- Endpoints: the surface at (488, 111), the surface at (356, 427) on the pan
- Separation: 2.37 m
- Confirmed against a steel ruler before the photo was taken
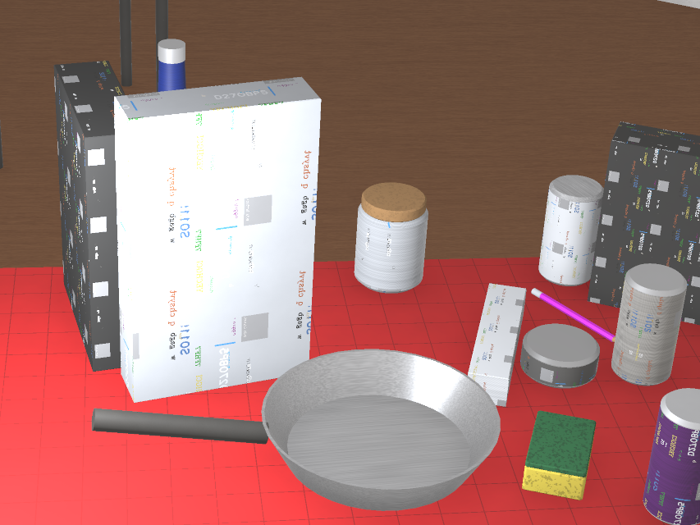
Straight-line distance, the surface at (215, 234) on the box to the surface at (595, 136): 2.36 m.
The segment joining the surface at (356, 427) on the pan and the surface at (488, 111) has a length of 2.37 m.
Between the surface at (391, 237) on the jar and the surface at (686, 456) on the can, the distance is 0.49 m.
